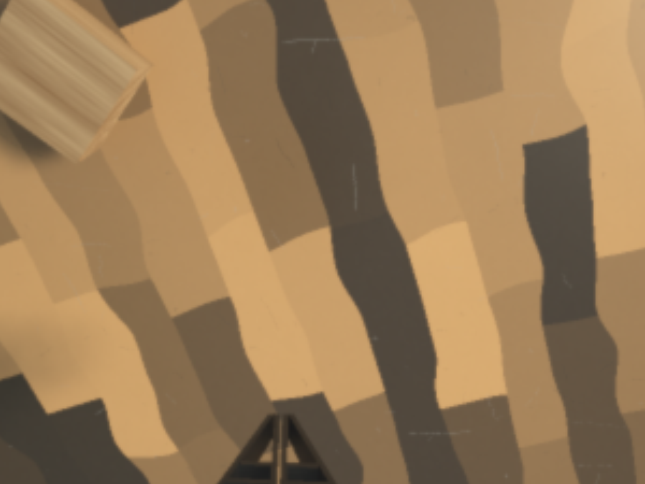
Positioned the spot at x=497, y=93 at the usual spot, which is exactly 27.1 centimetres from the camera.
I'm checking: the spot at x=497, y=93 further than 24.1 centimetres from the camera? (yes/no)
yes
